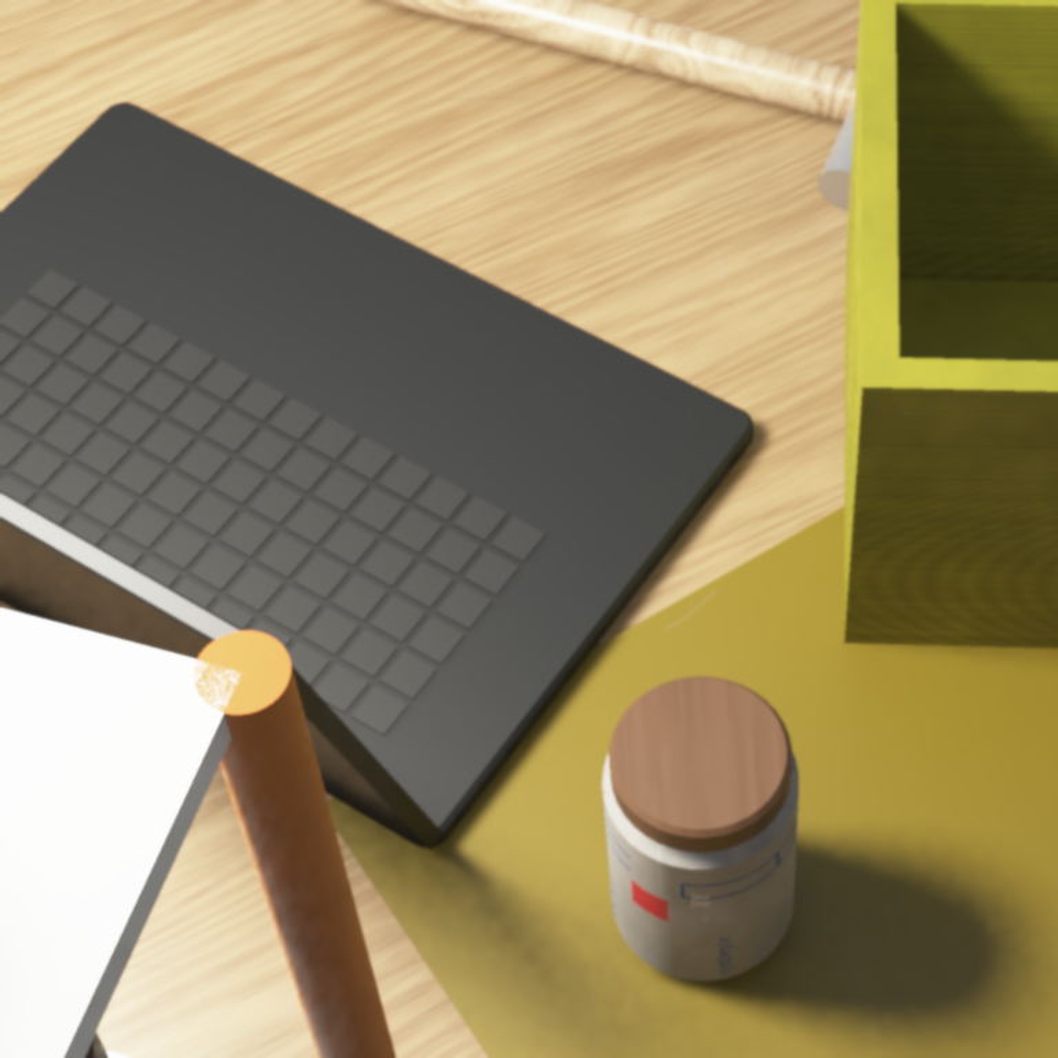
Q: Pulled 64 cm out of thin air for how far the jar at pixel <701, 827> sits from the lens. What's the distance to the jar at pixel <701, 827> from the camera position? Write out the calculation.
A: True size ≈ 6.5 cm
Edges: (606, 828), (796, 828)
Apparent size = 796 − 606 = 190 px
Focal length ≈ 2600 px
Distance = focal length × true size / apparent size = 2600 × 6.5 / 190 = 88.9 cm
